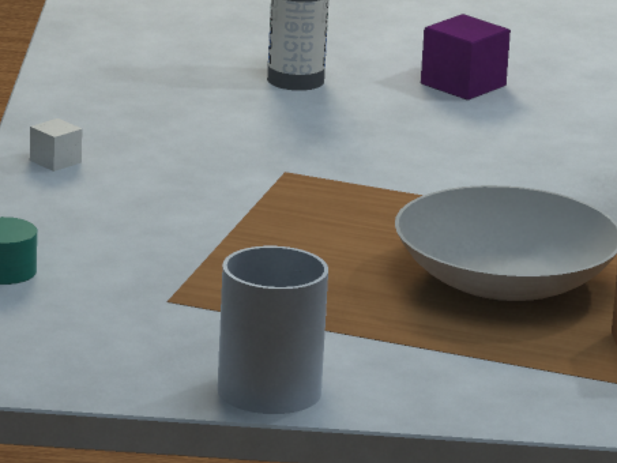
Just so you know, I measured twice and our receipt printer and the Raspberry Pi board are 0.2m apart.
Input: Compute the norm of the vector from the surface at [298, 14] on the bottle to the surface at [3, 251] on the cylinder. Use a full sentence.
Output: A straight line from the surface at [298, 14] on the bottle to the surface at [3, 251] on the cylinder would be 0.5m long.
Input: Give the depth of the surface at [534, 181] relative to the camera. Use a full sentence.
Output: Measured from the camera, the surface at [534, 181] is 2.81m away.
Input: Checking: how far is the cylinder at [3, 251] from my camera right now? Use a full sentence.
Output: The depth of the cylinder at [3, 251] is 2.56m.
